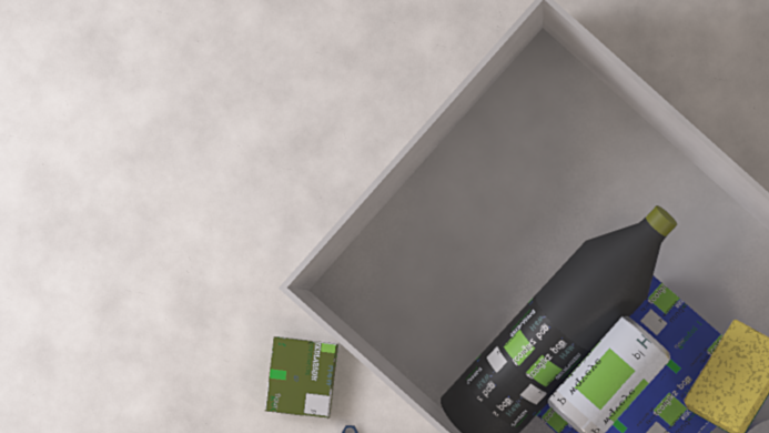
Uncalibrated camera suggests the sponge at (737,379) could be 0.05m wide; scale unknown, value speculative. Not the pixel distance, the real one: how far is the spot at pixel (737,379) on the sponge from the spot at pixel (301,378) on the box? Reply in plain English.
The Euclidean distance from the spot at pixel (737,379) on the sponge to the spot at pixel (301,378) on the box measures 0.48m.
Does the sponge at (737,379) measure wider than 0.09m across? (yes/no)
No.
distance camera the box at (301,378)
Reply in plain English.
In camera coordinates, the box at (301,378) has a depth of 2.39m.
